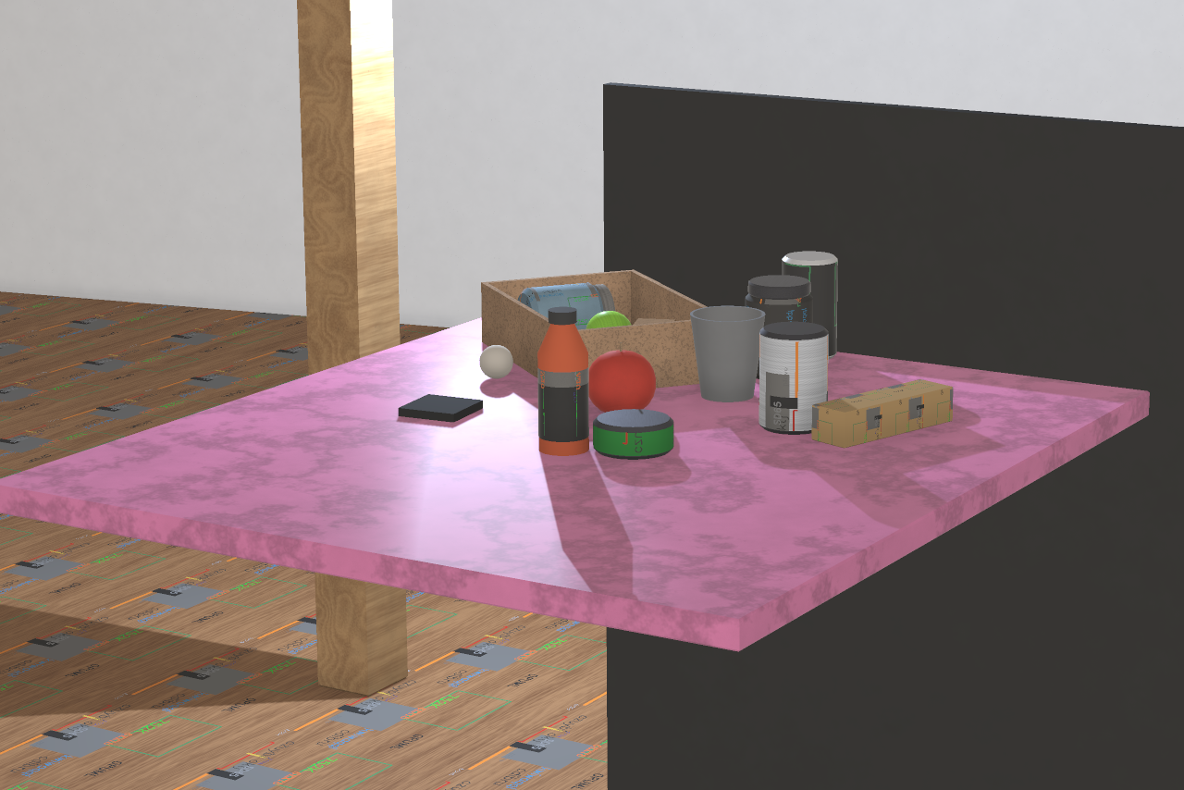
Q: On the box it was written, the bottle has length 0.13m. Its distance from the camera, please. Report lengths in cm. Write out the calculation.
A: Actual size = 13.0 cm (your figure)
Edges: (562, 307), (564, 455)
Size in the image = √((564 - 562)² + (455 - 307)²) = 148 px
Focal length ≈ 2970 px
Depth = focal length · actual size / size in the image = 2970 · 13.0 / 148 = 260.9 cm
